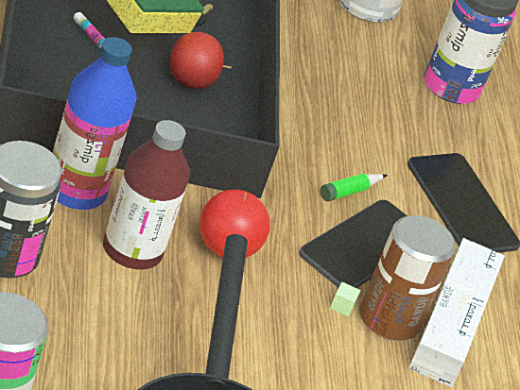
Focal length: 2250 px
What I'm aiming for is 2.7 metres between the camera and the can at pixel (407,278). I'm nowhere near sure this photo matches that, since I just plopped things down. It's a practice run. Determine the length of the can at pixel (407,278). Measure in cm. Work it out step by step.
Depth ≈ 226.9 cm
Edges: (382, 337), (432, 219)
Size in pixels = √((432 - 382)² + (337 - 219)²) = 128 px
Physical size = depth × size in pixels / focal length = 226.9 × 128 / 2250 = 12.9 cm
